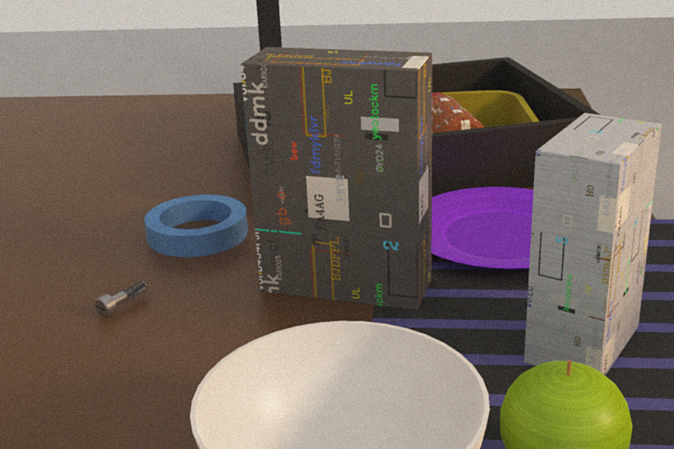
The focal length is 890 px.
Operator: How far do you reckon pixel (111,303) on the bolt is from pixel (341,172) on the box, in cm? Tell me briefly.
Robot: roughly 23.9 centimetres
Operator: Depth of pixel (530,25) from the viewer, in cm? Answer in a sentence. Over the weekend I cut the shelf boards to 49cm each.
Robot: I'd estimate 489.8 centimetres.
